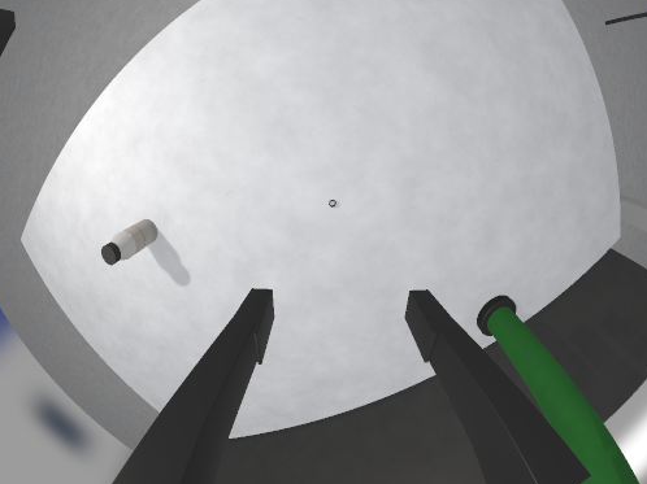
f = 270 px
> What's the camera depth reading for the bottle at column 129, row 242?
Around 31.8cm.
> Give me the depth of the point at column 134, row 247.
Around 32.9cm.
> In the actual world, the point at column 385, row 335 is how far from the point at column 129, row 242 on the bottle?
Around 45.5cm.
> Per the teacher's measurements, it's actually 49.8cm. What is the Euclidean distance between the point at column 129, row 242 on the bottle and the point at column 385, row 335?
49.8cm.
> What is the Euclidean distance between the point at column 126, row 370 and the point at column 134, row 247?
Around 51.5cm.
